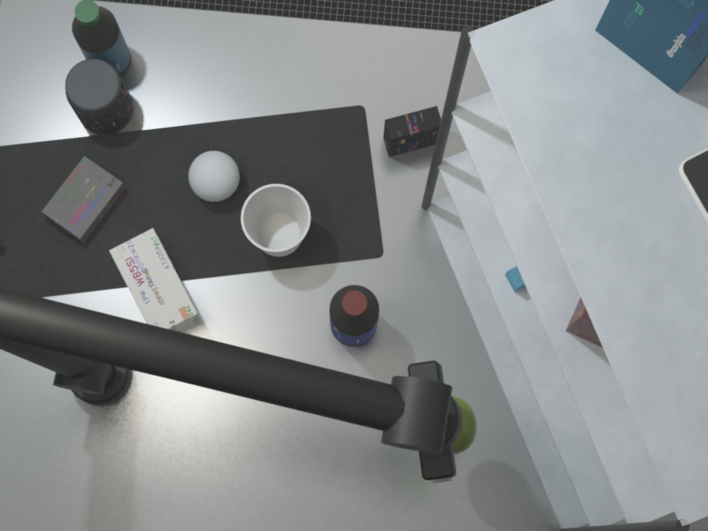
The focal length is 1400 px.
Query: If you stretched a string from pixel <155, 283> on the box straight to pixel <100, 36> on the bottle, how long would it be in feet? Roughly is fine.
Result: 1 foot
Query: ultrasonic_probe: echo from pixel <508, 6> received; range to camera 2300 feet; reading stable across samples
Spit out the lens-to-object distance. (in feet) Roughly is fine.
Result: That 2300 feet doesn't fit this picture. I'd estimate 8 feet.
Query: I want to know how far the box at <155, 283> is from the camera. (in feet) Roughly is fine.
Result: 6 feet
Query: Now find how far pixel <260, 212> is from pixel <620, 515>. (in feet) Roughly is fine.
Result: 2 feet
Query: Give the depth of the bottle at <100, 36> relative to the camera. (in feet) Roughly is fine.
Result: 6 feet
